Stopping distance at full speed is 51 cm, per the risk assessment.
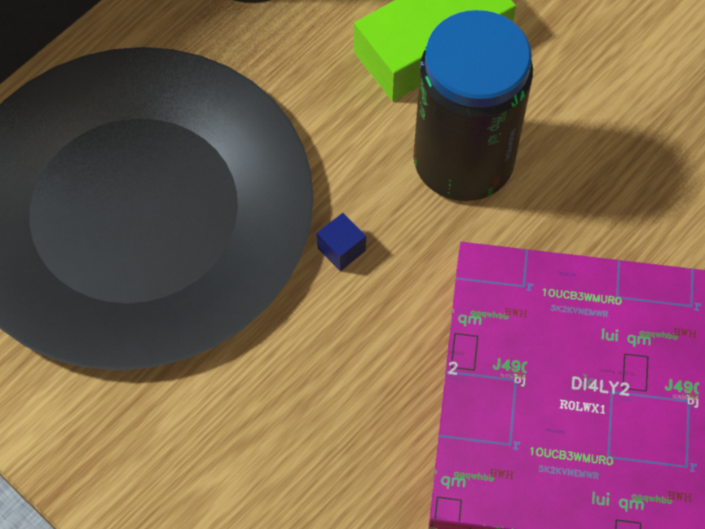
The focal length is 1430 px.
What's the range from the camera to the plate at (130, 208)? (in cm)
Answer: About 106.5 cm
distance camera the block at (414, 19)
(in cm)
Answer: About 109.3 cm
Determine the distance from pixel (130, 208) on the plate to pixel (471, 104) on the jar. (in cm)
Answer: About 27.8 cm
